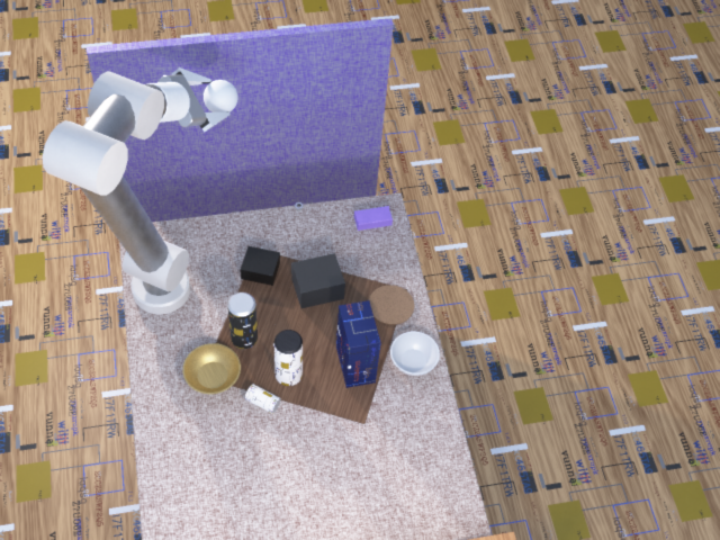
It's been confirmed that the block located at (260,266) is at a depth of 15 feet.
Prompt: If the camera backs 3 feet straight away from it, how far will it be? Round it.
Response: 18 feet

